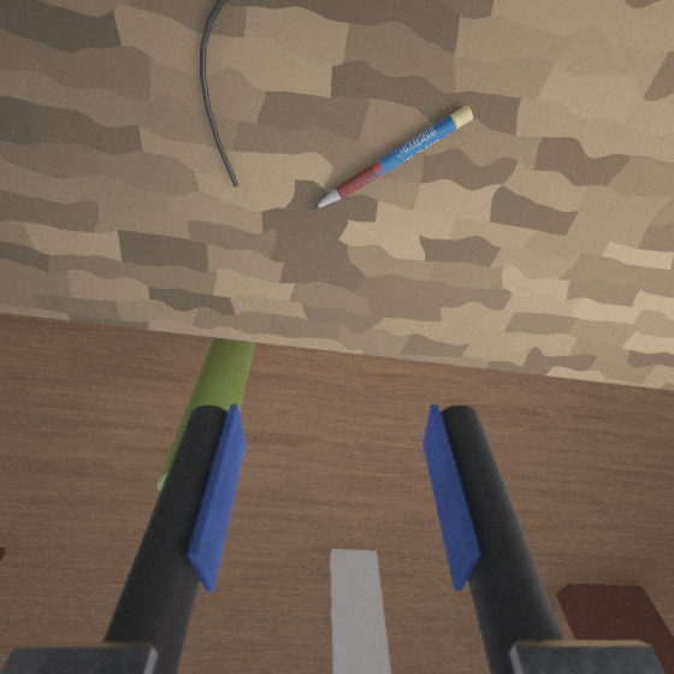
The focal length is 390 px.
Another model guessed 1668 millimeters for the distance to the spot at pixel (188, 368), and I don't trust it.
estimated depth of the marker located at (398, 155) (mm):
322
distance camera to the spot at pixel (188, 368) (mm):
1250
